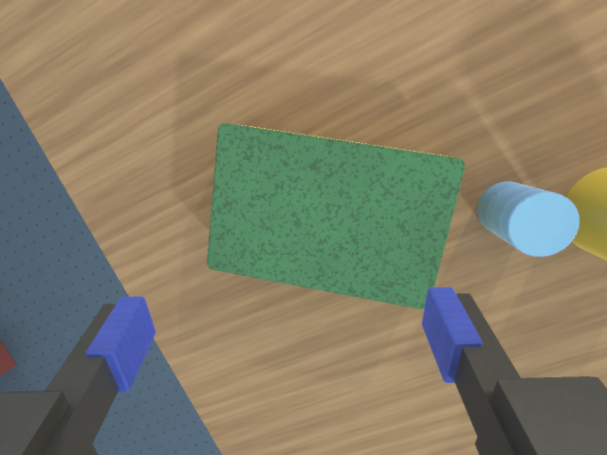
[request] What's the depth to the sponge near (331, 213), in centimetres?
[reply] 17 cm
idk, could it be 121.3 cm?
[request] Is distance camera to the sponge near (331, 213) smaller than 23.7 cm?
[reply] yes
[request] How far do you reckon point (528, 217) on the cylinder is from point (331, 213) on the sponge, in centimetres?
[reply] 8.2 cm
